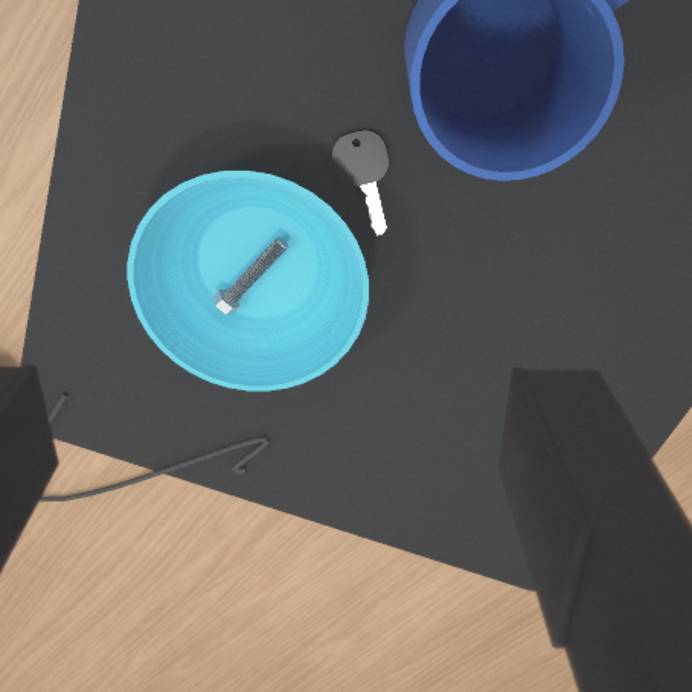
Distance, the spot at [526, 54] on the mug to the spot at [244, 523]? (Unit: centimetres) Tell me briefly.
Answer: Estimated: 32.6 cm.
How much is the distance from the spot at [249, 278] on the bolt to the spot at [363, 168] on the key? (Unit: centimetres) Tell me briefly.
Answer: Close to 8 cm.
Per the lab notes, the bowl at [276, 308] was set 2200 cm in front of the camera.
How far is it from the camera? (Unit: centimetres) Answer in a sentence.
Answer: About 37.5 cm, going by the photo. Is 2200 cm a typo?
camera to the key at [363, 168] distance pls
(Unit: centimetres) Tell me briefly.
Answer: Roughly 33.4 cm from the viewpoint.
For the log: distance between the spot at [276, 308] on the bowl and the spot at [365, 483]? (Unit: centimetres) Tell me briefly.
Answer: About 13.3 cm, straight-line.
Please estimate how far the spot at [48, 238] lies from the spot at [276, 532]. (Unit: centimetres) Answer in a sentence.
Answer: It's about 23.5 cm.
